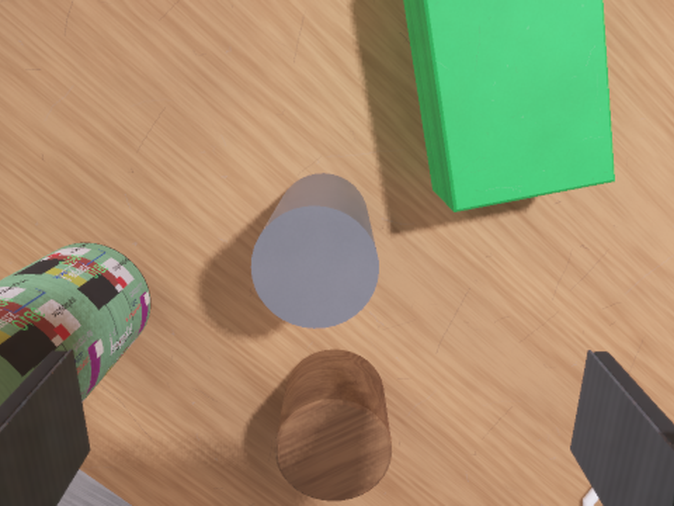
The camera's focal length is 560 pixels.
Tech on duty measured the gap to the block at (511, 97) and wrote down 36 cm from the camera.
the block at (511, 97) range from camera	36 cm
